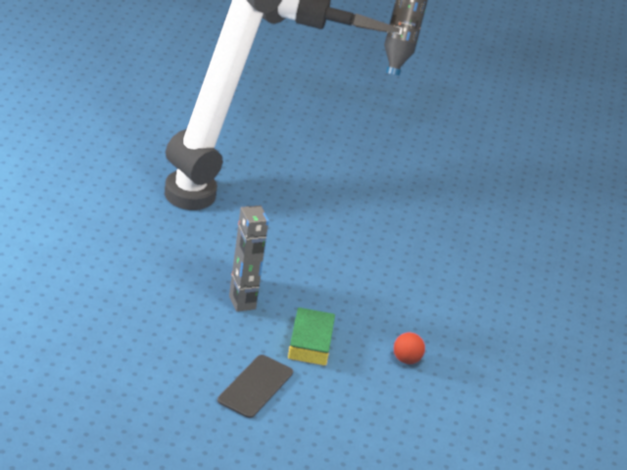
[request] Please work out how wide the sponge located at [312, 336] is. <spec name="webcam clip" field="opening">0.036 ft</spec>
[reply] It measures about 0.2 ft.
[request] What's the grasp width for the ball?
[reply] Probably around 0.2 ft.
